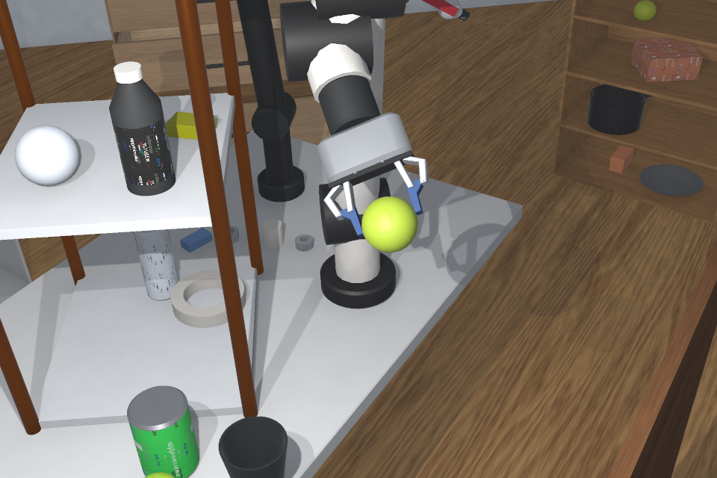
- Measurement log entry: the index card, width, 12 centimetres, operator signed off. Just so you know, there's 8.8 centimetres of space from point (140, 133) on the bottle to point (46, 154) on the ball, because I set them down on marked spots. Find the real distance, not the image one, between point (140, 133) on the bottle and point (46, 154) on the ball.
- Straight line: 8.8 centimetres.
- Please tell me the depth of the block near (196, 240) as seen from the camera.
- 104.8 centimetres.
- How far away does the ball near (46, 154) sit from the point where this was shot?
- The camera is 69.8 centimetres from the ball near (46, 154).
